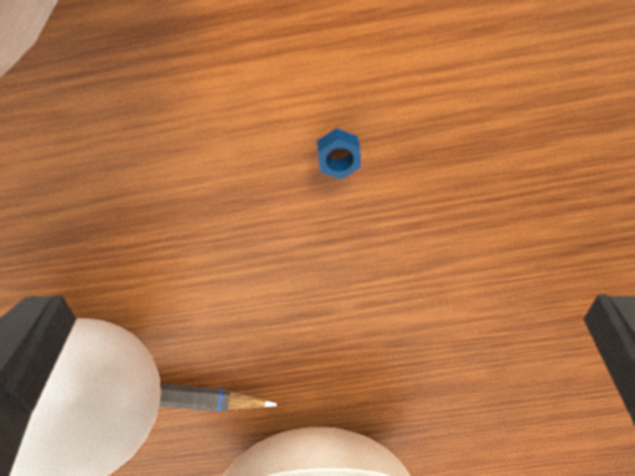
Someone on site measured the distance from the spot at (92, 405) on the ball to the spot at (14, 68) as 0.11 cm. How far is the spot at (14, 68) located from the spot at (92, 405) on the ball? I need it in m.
0.11 cm can't be right. It looks like about 0.108 m.
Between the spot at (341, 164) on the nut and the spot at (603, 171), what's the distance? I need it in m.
The distance is about 0.091 m.
